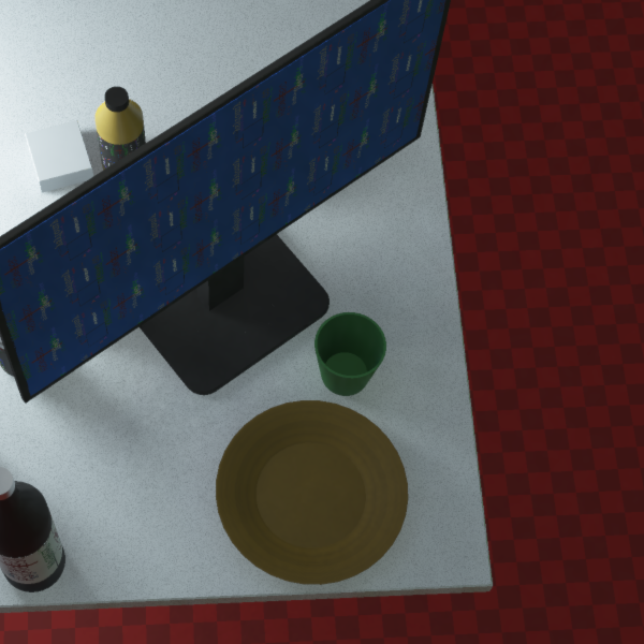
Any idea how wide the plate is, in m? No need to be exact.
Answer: 0.2
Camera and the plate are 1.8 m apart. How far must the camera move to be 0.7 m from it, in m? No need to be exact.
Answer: 1.1
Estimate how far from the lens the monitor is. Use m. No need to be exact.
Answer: 1.6
